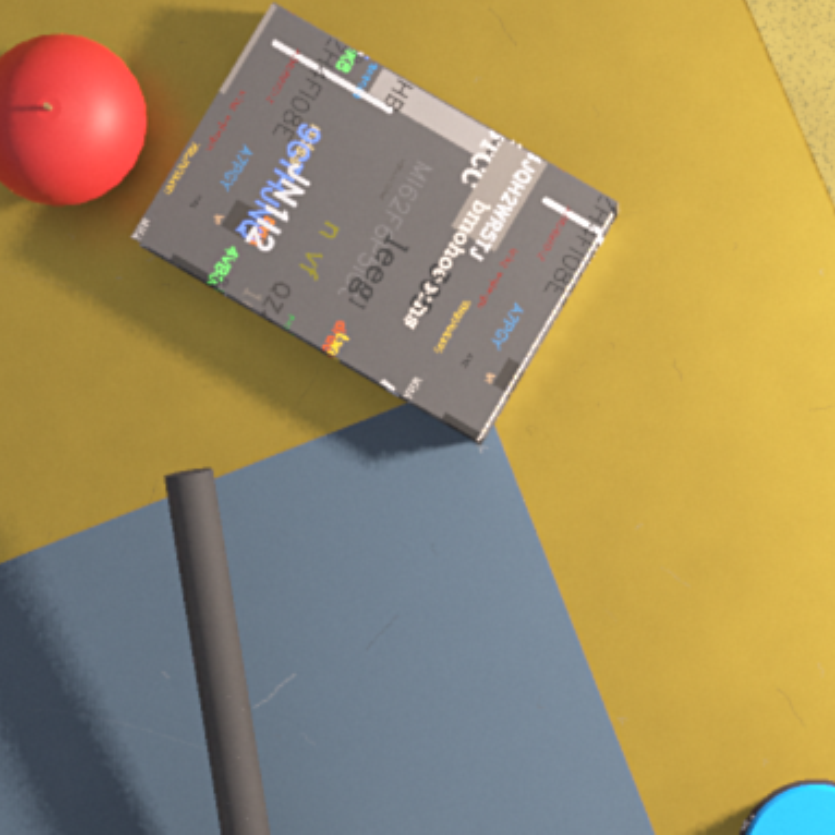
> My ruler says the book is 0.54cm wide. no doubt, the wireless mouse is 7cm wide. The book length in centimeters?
18cm
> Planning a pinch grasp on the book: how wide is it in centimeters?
It looks closer to 13cm, so I'd double-check that 0.54cm.
